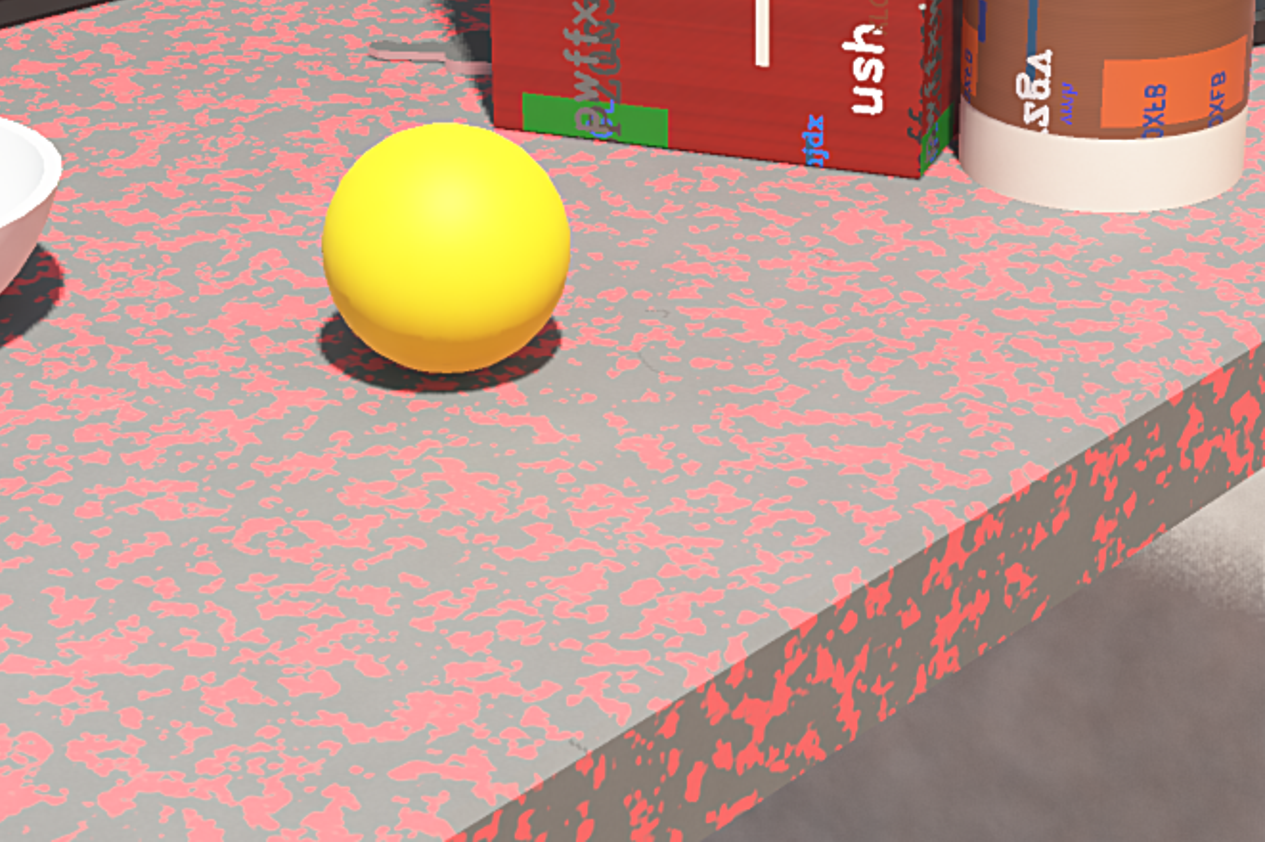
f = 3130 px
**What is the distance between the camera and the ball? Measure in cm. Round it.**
52

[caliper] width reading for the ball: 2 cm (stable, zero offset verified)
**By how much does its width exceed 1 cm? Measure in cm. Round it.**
1

